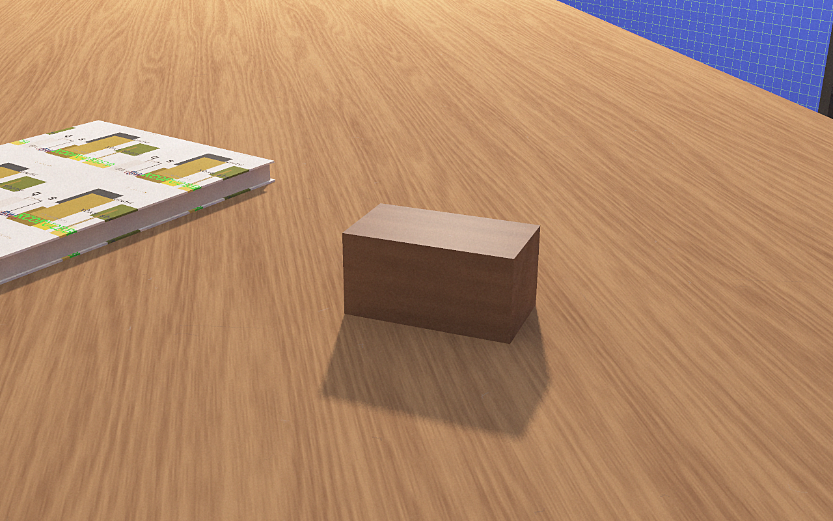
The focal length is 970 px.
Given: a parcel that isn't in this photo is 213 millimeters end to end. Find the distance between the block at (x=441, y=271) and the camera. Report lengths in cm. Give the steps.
Physical size ≈ 7.2 cm
Endpoints: (343, 259), (536, 286)
Apparent size = √((536 - 343)² + (286 - 259)²) = 195 px
Distance from the camera = focal length · physical size / apparent size = 970 · 7.2 / 195 = 35.8 cm
